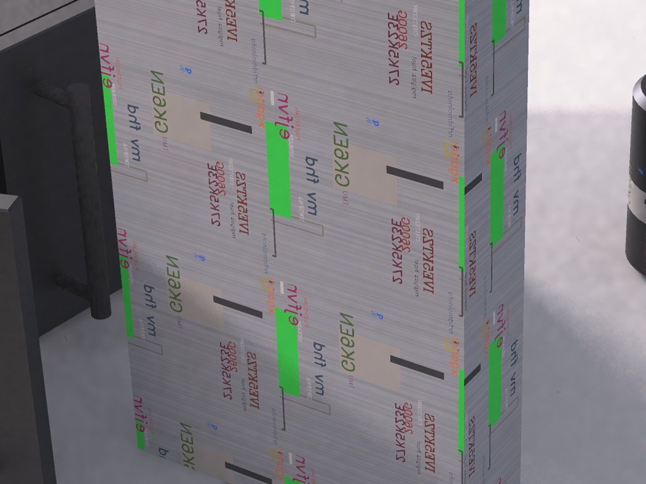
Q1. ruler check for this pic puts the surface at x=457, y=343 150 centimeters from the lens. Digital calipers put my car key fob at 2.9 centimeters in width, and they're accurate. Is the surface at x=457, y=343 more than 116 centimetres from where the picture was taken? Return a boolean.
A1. true

